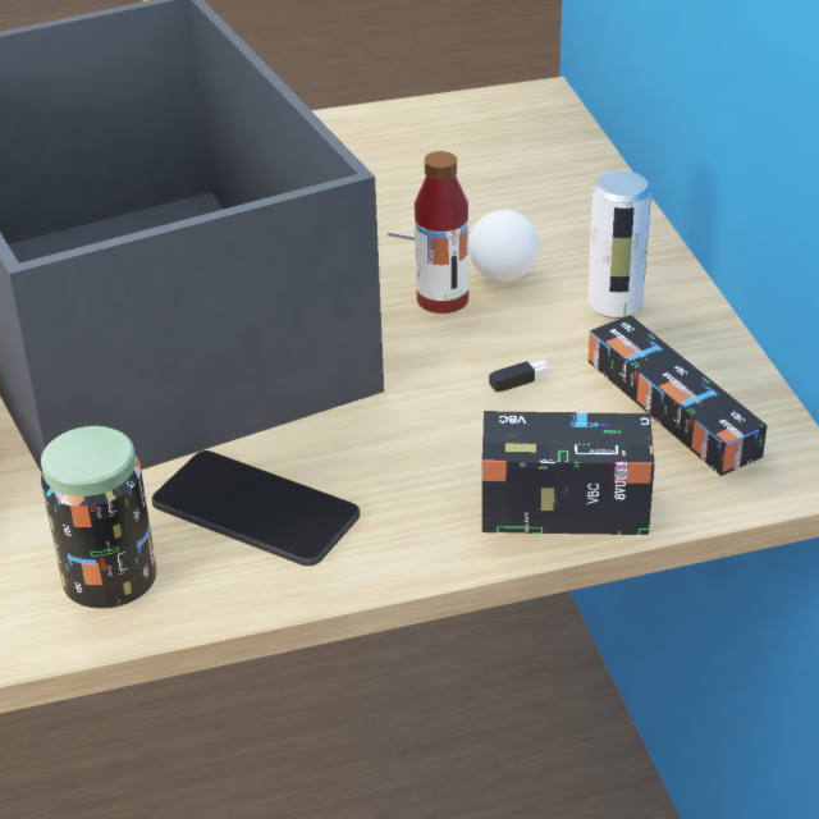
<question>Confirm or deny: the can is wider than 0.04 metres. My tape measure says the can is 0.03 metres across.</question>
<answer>no</answer>
